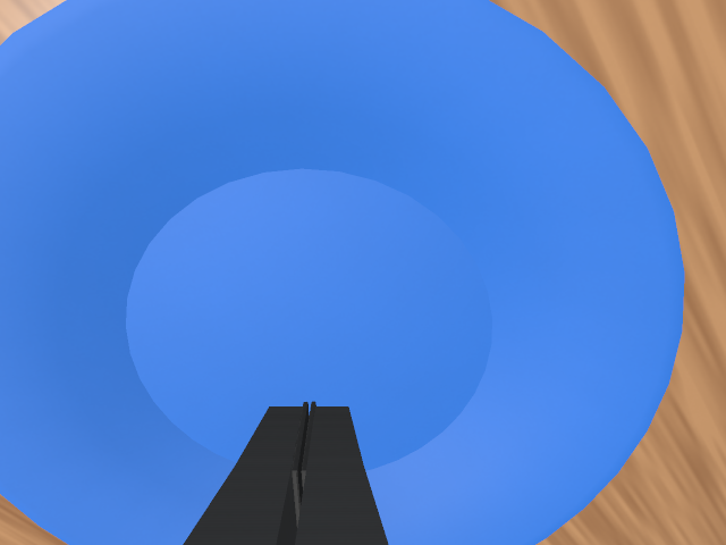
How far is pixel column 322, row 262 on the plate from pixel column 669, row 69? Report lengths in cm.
8.1

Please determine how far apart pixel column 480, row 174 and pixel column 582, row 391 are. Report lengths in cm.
5.9

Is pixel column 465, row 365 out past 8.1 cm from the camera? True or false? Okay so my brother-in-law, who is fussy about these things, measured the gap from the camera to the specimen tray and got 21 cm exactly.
True.

